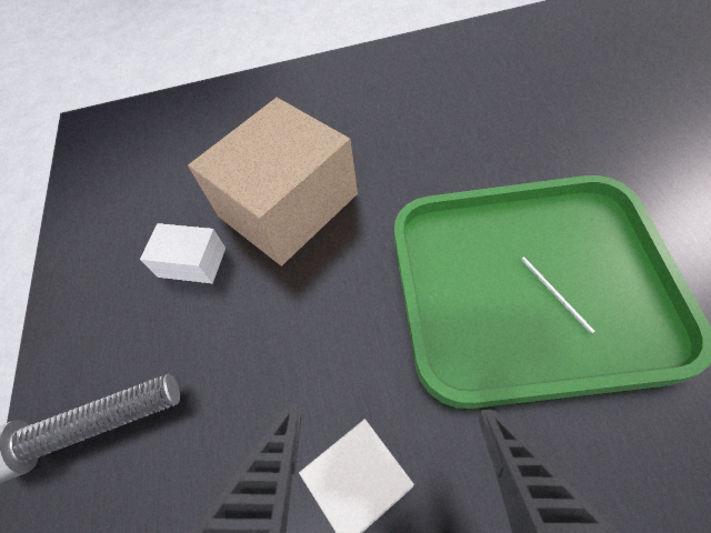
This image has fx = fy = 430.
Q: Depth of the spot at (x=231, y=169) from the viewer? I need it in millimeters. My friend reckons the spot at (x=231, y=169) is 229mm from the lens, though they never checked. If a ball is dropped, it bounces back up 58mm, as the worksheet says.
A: Estimated at 290mm.
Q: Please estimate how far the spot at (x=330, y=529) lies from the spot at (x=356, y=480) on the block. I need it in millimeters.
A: ~37mm
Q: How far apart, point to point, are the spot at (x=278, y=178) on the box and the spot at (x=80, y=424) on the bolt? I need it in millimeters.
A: My estimate is 186mm.
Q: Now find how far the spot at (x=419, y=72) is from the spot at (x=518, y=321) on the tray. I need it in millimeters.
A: Close to 263mm.
